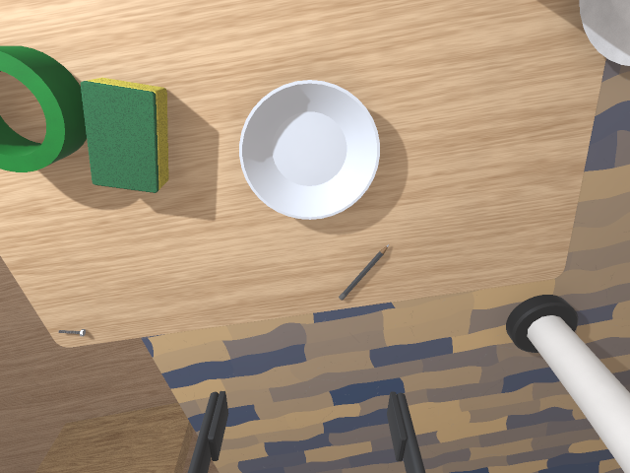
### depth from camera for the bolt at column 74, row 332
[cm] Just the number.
50.2

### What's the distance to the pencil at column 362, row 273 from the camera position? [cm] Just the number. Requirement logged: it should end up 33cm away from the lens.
47.4

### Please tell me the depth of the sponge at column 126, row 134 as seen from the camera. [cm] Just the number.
35.2

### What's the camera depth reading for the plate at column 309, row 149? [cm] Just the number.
40

